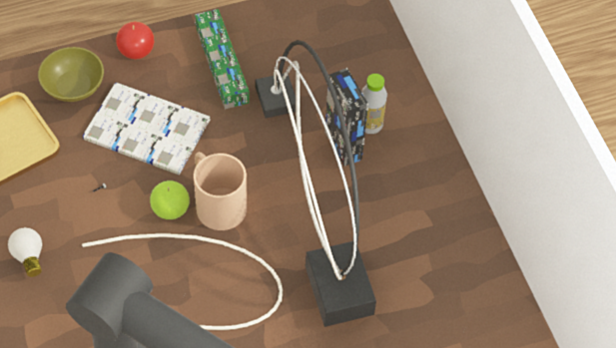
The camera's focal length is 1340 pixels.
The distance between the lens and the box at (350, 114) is 2.26 m.
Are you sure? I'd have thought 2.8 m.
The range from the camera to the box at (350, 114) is 2.26 m.
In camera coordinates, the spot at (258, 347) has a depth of 2.2 m.
